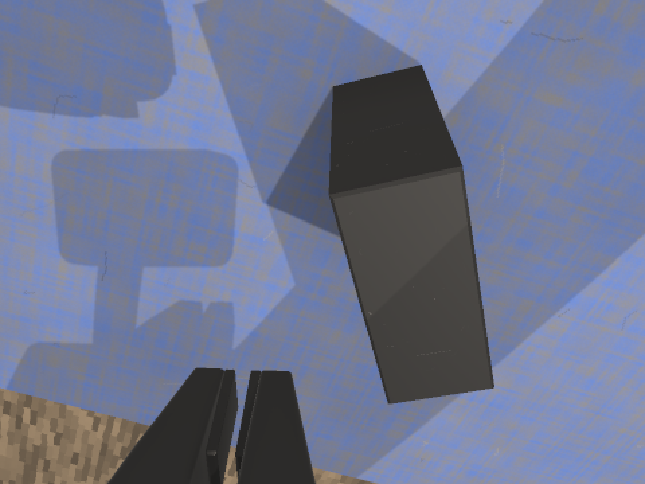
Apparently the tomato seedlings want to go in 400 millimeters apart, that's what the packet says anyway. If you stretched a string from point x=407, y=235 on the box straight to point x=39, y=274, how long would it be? 165 millimeters.
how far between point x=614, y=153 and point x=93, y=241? 187 millimeters.
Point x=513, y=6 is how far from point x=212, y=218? 120 millimeters.
